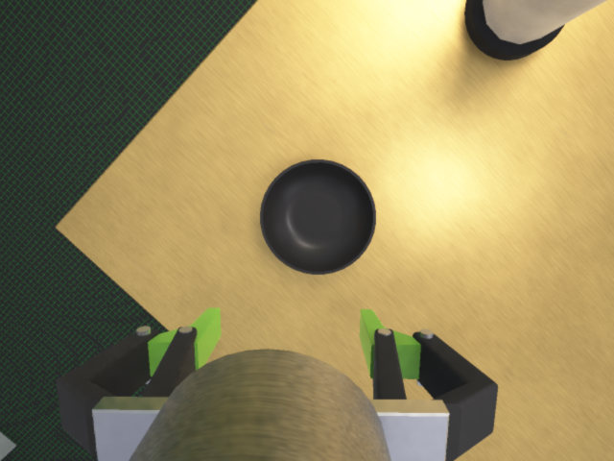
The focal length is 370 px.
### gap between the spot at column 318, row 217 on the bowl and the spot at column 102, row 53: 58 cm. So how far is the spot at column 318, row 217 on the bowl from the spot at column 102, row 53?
58 cm

